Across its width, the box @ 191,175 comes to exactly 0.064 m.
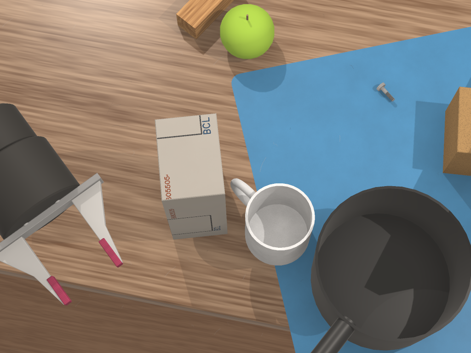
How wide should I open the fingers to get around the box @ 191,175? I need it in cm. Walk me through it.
Real size = 6.4 cm (given)
No estimate is needed, so the answer is 6.4 cm.
